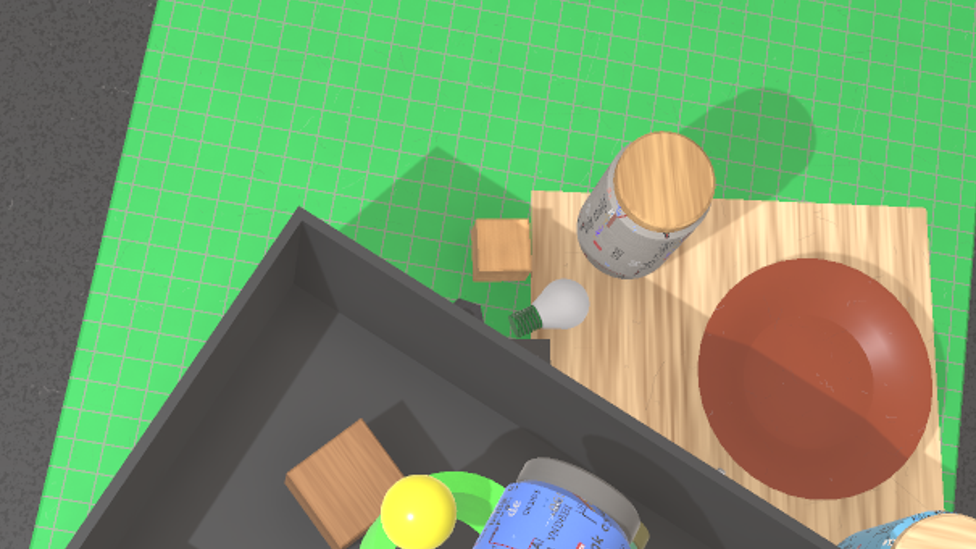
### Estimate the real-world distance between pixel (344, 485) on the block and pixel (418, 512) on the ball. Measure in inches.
4.1 inches

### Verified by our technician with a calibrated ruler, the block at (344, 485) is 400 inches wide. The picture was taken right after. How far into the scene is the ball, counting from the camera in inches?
41.7 inches

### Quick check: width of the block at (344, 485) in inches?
Roughly 2.3 inches. The 400 inches figure must have the wrong number or unit.

